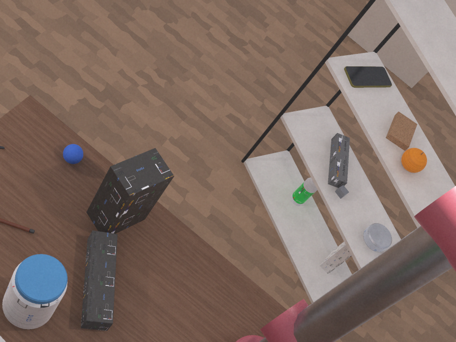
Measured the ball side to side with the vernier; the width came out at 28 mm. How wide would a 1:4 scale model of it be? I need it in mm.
7 mm.

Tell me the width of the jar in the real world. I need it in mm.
63 mm.

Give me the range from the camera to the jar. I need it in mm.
836 mm.

